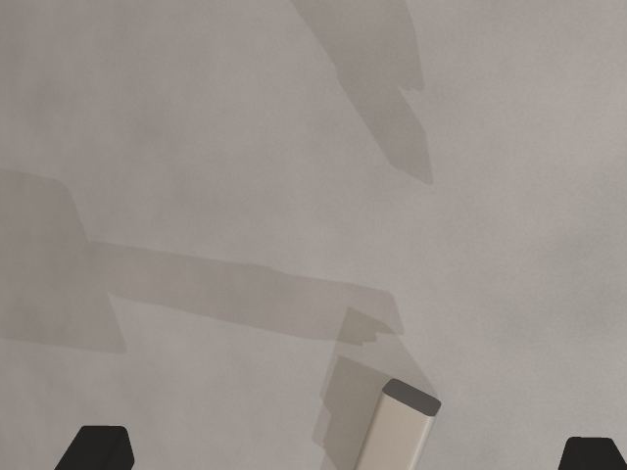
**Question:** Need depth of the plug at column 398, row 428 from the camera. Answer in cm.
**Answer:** 15 cm

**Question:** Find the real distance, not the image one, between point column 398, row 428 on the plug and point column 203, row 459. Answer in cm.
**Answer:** 10 cm

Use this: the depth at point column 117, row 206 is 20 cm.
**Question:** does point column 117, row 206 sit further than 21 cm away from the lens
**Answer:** no

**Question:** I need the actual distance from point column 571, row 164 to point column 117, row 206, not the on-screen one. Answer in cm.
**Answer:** 17 cm

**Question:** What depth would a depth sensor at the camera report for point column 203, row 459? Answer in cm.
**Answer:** 19 cm

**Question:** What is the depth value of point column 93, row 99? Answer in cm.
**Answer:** 20 cm

